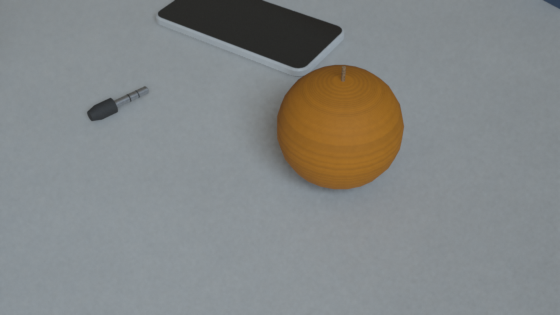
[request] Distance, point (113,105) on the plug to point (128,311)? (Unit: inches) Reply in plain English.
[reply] My estimate is 7.1 in.
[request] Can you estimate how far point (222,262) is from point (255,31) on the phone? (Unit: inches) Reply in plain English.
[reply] Around 9.5 in.
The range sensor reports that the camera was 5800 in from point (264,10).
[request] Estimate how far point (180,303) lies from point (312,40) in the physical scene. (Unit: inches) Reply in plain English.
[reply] Close to 10.7 in.
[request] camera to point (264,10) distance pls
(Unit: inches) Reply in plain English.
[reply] About 24.3 in, going by the photo. Is 5800 in a typo?
